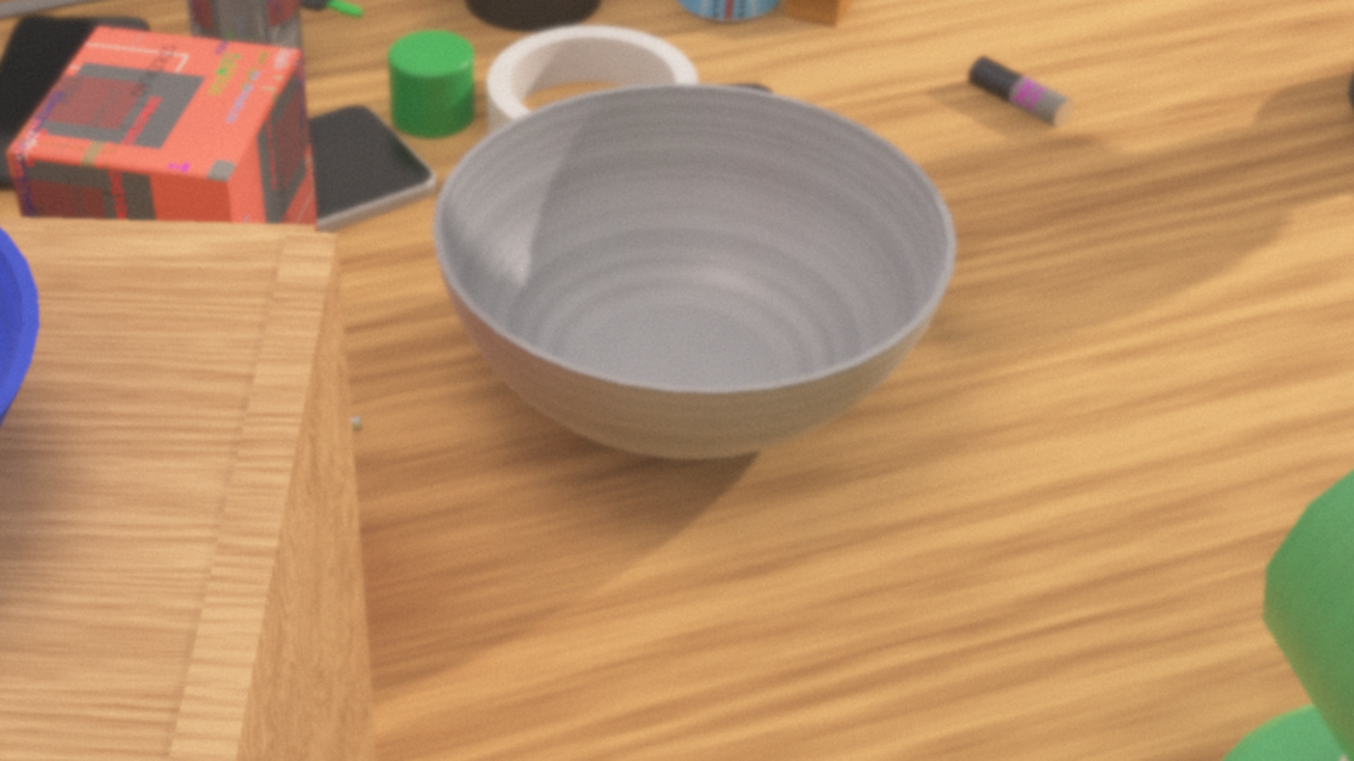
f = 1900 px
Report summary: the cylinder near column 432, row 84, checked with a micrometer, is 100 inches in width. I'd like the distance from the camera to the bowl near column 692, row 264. 31 inches
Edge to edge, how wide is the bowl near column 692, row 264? 7.4 inches
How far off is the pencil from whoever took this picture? 38.1 inches
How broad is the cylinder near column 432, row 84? It looks closer to 1.5 inches, so I'd double-check that 100 inches.
